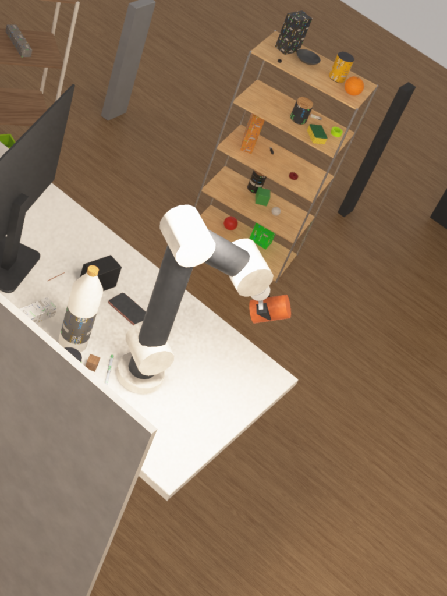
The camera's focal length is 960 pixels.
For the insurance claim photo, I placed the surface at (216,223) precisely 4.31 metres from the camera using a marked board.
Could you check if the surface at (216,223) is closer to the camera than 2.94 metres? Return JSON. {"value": false}
